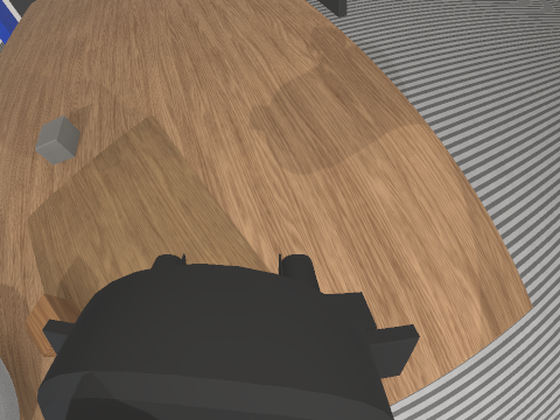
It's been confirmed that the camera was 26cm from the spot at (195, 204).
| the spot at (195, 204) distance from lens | 26cm |
